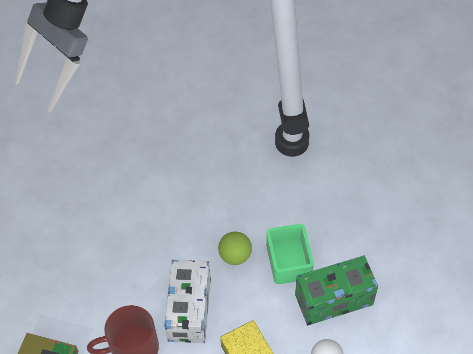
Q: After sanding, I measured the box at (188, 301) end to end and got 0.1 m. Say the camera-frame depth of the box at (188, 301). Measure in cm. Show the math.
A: True span ~ 10.0 cm (given)
Edges: (184, 342), (191, 261)
Span in pixels = sqrt((191 - 184)**2 + (342 - 261)**2) = 81 px
Focal length ~ 910 px
Depth = focal length * true span / span in pixels = 910 * 10.0 / 81 = 112.3 cm
